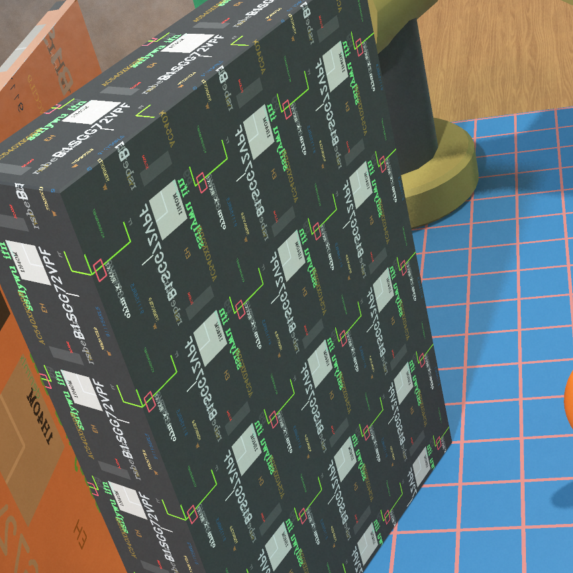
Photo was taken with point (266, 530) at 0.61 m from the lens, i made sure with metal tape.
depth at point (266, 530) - 0.61 m.
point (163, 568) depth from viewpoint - 0.59 m.
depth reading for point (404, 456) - 0.73 m.
